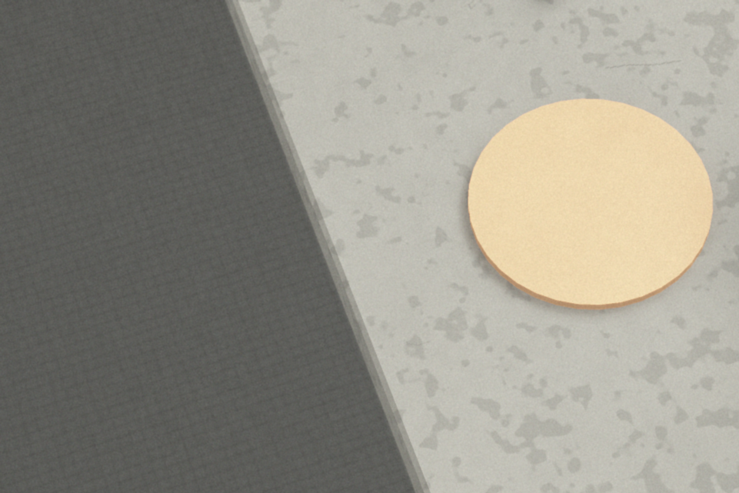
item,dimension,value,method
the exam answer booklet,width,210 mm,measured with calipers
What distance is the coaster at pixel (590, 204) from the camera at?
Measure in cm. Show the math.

True span ≈ 9.8 cm
Opposite edges: (468, 204), (712, 204)
Span in pixels = 712 − 468 = 244 px
Focal length ≈ 1970 px
Distance = focal length × true span ÷ span in pixels = 1970 × 9.8 ÷ 244 = 79.1 cm
